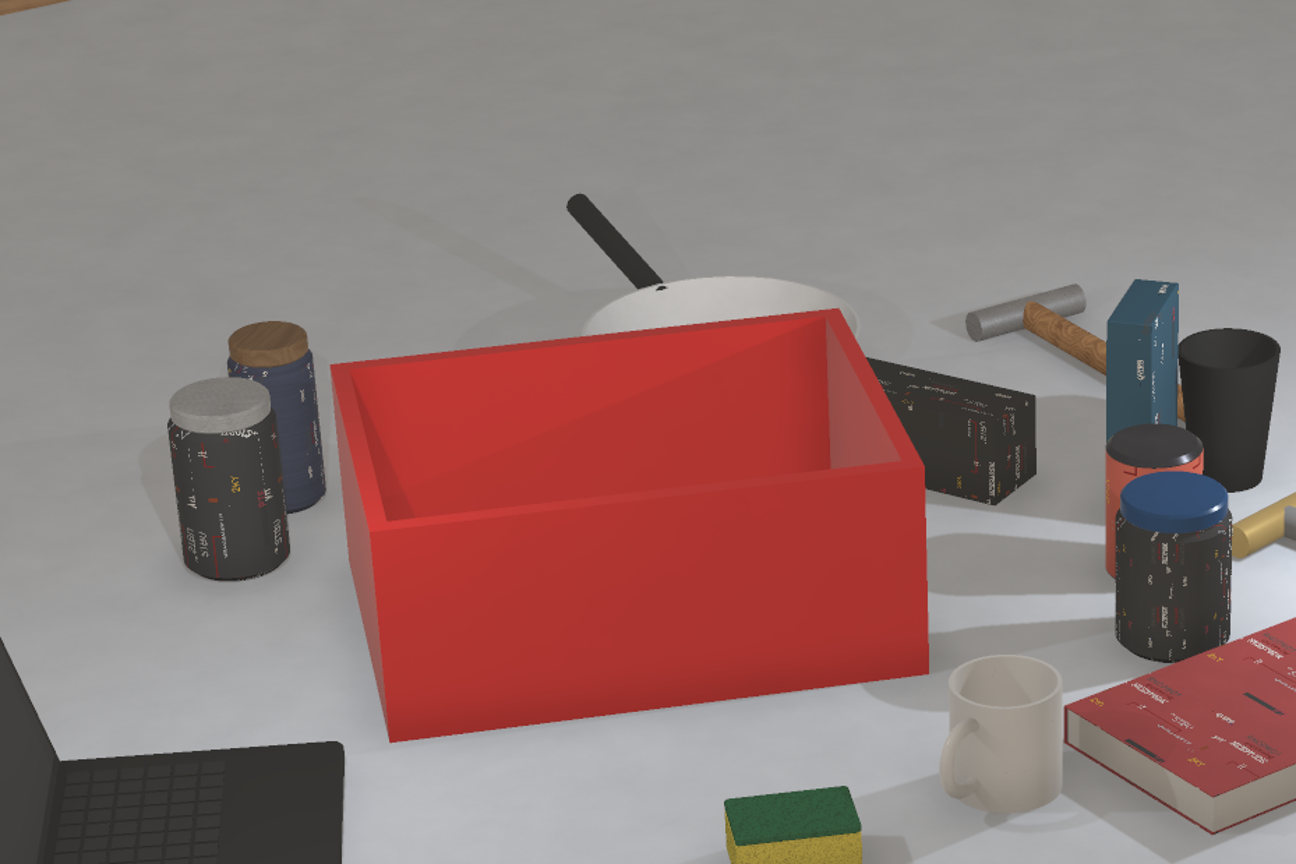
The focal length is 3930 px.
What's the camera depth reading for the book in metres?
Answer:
2.77 metres
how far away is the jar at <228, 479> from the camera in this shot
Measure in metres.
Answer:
3.03 metres
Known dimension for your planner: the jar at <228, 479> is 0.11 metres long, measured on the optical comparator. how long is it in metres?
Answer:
0.11 metres
